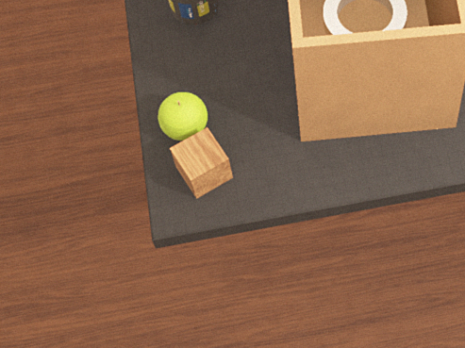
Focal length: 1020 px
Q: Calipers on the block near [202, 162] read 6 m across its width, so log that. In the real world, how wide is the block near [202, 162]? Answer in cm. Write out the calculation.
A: 6 m can't be right, so I'll go by the picture.
Depth ≈ 122.4 cm
Opposite edges: (181, 174), (221, 151)
Size in pixels = sqrt((221 - 181)^2 + (174 - 151)^2) = 46 px
Real size = depth * size in pixels / focal length = 122.4 * 46 / 1020 = 5.5 cm
